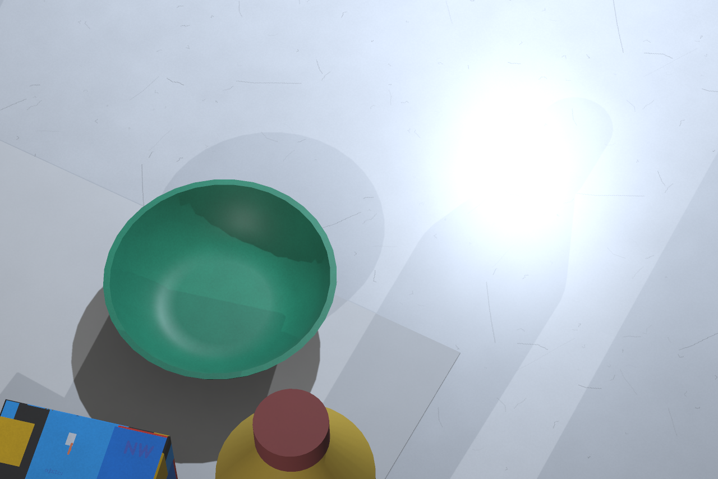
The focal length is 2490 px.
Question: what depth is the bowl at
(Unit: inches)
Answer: 46.1 in

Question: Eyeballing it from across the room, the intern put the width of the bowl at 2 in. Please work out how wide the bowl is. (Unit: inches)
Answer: 4.2 in

